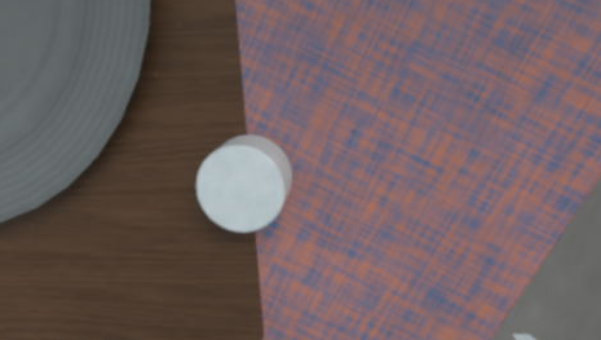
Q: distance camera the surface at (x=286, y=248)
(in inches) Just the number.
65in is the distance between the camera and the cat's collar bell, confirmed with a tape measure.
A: 10.8
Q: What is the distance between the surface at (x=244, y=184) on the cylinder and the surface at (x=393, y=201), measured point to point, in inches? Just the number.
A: 2.8
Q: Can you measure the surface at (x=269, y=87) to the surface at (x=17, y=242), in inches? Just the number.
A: 6.3
